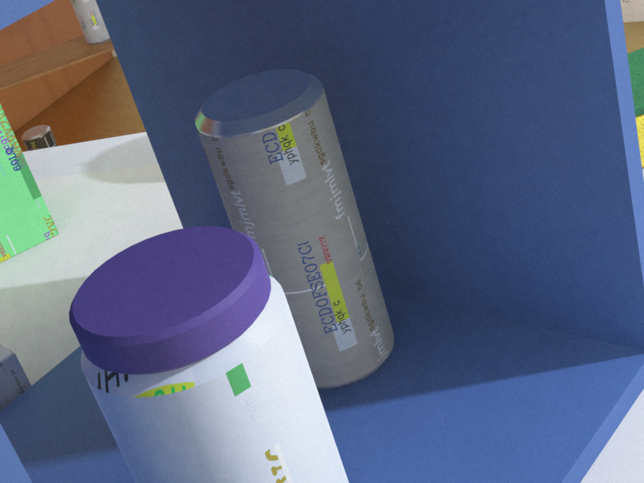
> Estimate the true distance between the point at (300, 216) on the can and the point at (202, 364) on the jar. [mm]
Straight line: 110 millimeters.
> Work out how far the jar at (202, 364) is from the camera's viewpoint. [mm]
The camera is 334 millimeters from the jar at (202, 364).
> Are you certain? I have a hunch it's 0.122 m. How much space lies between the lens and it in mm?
It's roughly 334 millimeters from the lens.
